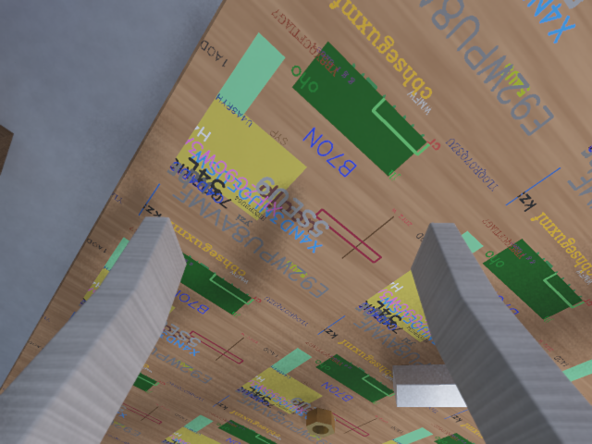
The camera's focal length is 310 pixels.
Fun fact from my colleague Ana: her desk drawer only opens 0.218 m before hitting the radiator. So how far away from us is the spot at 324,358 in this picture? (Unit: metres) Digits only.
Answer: 0.274
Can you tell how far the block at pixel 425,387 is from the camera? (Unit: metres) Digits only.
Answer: 0.252
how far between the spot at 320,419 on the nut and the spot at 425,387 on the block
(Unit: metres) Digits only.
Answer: 0.113
